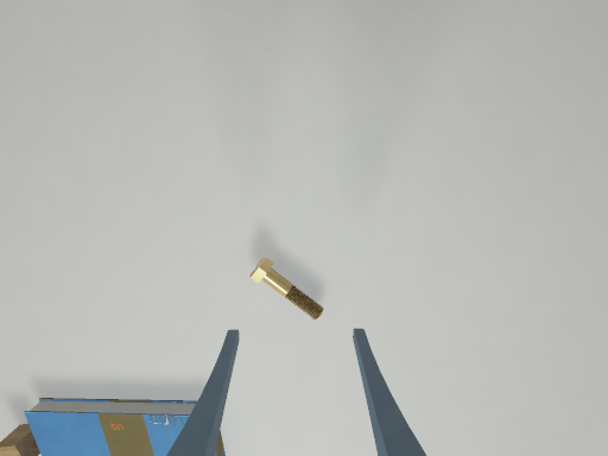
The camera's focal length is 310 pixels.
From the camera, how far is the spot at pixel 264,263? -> 18.8 centimeters.
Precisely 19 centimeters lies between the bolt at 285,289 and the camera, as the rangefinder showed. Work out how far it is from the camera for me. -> 19 centimeters.
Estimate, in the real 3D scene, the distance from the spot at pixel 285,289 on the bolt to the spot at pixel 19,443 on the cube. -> 26 centimeters.
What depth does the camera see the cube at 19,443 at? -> 24.6 centimeters.
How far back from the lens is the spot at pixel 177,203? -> 19.6 centimeters.
